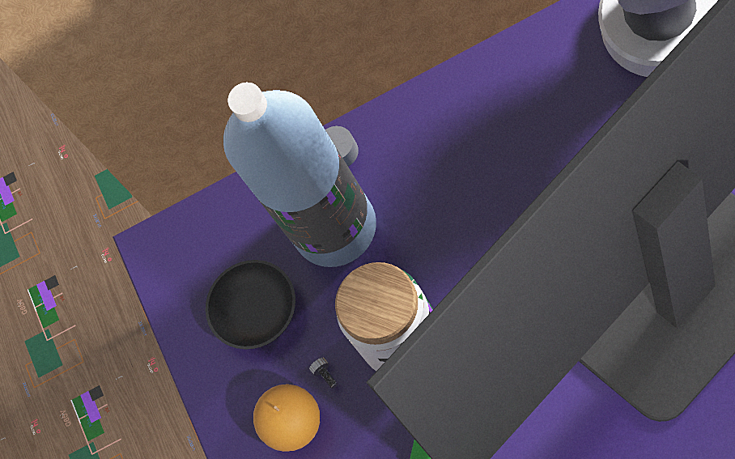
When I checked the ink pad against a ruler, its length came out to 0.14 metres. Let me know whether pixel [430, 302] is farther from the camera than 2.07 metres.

No

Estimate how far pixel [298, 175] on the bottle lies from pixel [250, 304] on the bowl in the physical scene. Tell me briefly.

Straight line: 0.25 metres.

